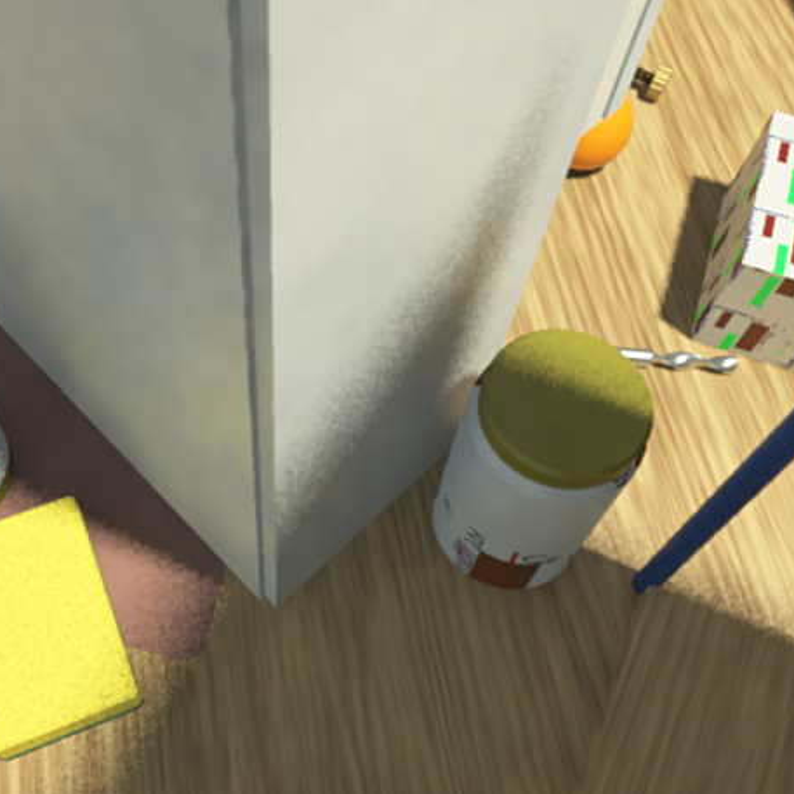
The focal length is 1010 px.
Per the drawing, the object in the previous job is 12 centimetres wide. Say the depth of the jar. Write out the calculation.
Actual size ~ 7.6 cm
Edge pixels: (466, 404), (606, 510)
Size in the image = sqrt((606 - 466)**2 + (510 - 404)**2) = 176 px
Distance from the camera = focal length * actual size / size in the image = 1010 * 7.6 / 176 = 43.6 cm
